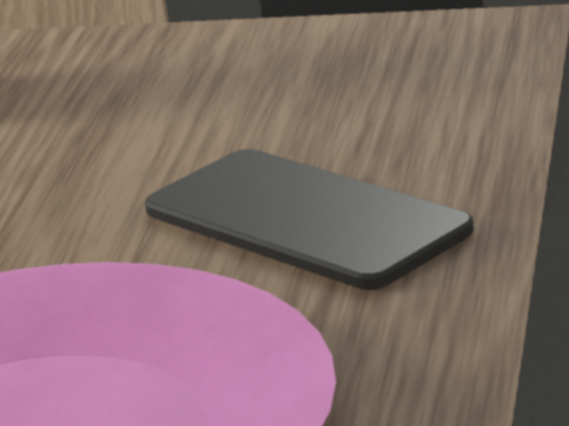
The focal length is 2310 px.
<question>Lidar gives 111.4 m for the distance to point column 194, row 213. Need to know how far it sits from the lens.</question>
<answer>111.4 m can't be right. It looks like about 111.4 centimeters.</answer>
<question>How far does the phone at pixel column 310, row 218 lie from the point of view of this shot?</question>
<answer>109.5 centimeters</answer>
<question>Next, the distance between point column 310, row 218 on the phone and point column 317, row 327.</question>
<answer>9.5 centimeters</answer>
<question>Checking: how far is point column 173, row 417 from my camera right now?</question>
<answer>94.8 centimeters</answer>
